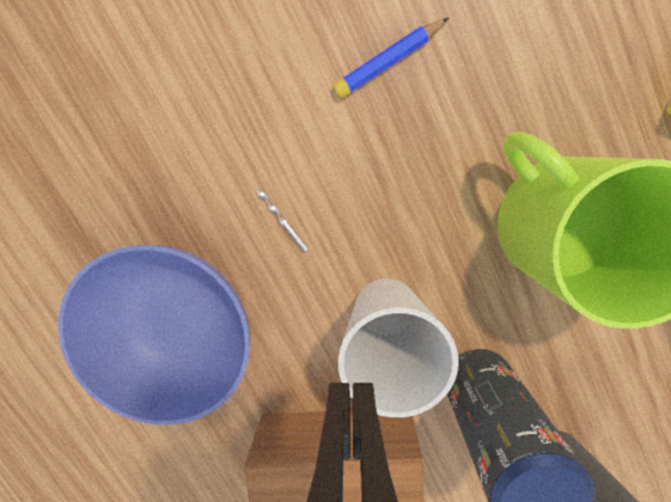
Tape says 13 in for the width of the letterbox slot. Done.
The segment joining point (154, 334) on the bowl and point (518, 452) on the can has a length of 10.5 in.
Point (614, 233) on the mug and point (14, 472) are 20.4 in apart.
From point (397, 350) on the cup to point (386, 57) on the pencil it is 7.8 in.
